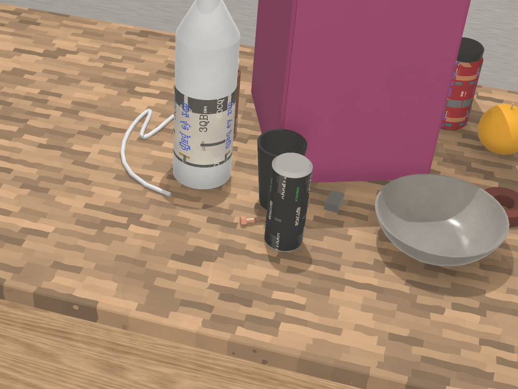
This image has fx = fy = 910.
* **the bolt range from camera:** 1.278 m.
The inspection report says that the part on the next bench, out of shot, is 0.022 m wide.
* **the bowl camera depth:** 1.295 m.
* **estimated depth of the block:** 1.309 m.
